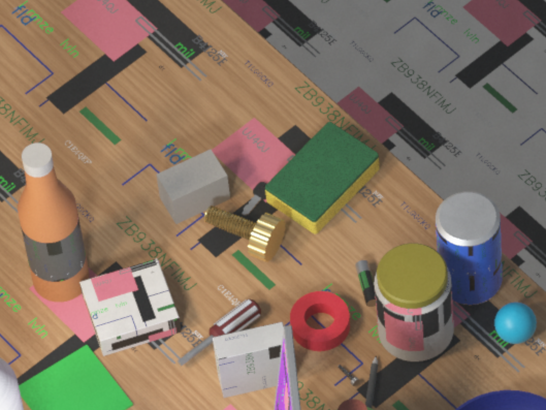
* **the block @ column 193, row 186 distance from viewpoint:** 4.4m.
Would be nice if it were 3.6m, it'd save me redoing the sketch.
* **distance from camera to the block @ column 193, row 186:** 4.4m.
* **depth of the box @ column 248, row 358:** 4.3m.
